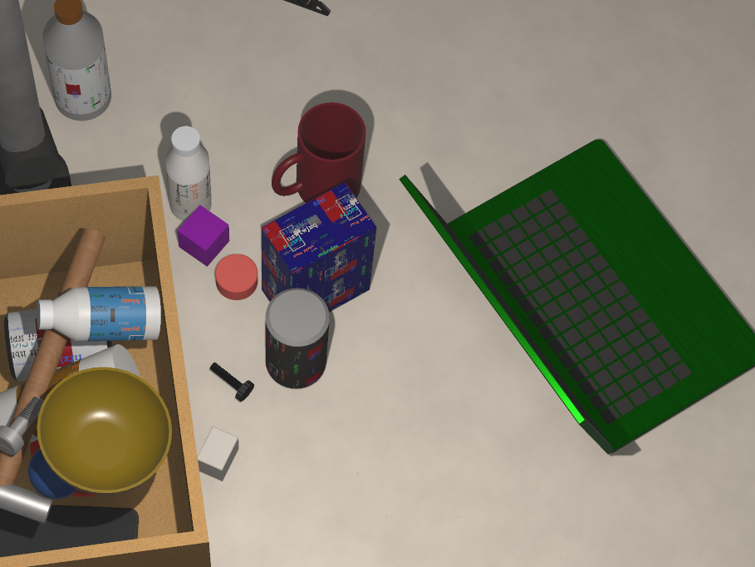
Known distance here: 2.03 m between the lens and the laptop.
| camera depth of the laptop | 2.03 m |
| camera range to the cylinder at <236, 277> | 2.03 m |
